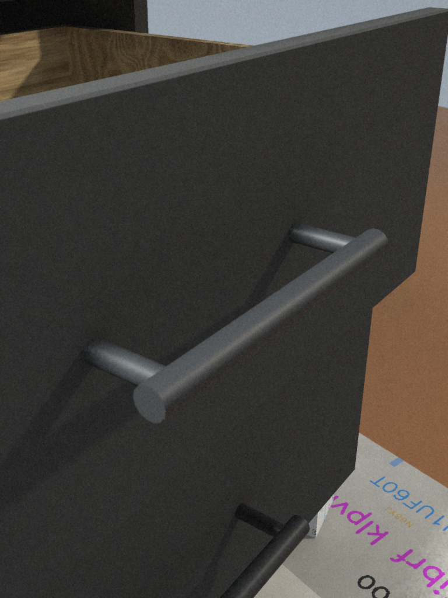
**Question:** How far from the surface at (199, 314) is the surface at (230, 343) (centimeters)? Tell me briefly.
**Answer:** roughly 4.6cm

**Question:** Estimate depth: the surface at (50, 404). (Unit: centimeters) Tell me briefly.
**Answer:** 19.9cm from the camera.

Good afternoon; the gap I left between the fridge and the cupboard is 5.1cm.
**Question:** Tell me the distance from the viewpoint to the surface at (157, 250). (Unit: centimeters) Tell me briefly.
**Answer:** Around 21.9cm.

